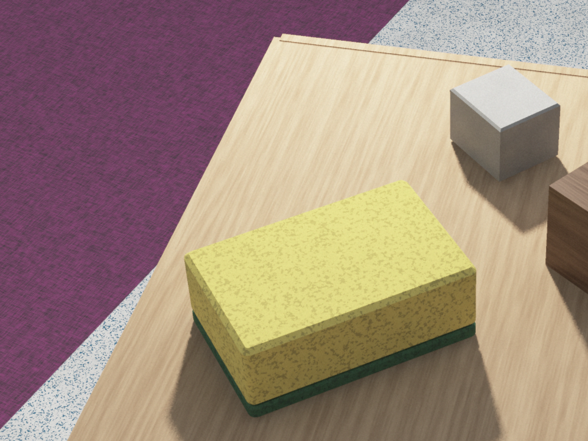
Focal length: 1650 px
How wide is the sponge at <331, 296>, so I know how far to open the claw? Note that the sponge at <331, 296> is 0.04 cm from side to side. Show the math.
0.04 cm can't be right, so I'll go by the picture.
Distance from the camera ≈ 63.3 cm
Edge pixels: (304, 213), (365, 376)
Span in pixels = sqrt((365 - 304)^2 + (376 - 213)^2) = 174 px
Physical span = distance from the camera * span in pixels / focal length = 63.3 * 174 / 1650 = 6.7 cm
